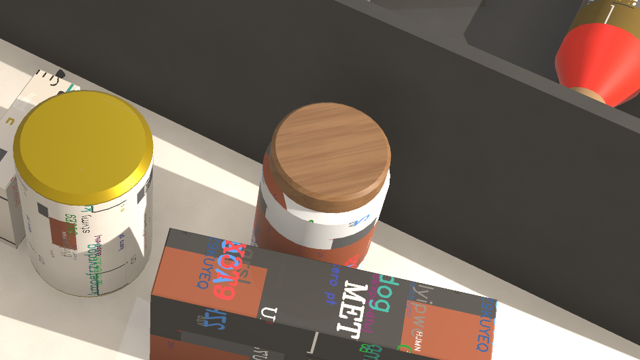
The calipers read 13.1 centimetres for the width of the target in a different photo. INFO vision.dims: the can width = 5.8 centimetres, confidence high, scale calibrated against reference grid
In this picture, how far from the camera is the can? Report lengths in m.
0.494 metres.
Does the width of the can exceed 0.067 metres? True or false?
false
